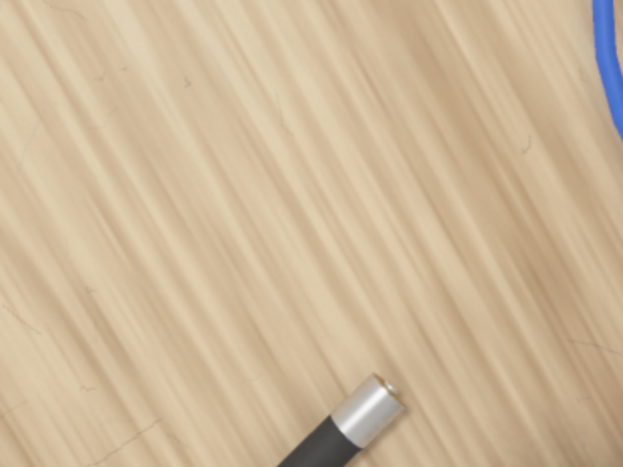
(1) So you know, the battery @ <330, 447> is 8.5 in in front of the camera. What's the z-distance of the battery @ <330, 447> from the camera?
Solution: 8.5 in
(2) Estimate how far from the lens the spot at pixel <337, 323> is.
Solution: around 9 in
